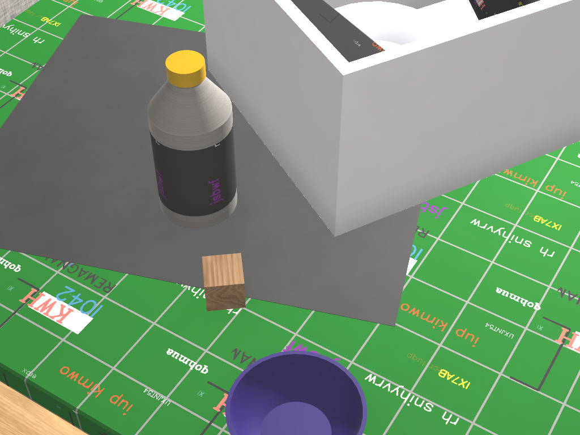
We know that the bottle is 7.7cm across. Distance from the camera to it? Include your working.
Real size ≈ 7.7 cm (your figure)
Edges: (151, 144), (233, 134)
Apparent size = √((233 - 151)² + (144 - 134)²) = 83 px
Focal length ≈ 940 px
Depth = focal length · real size / apparent size = 940 · 7.7 / 83 = 87.2 cm
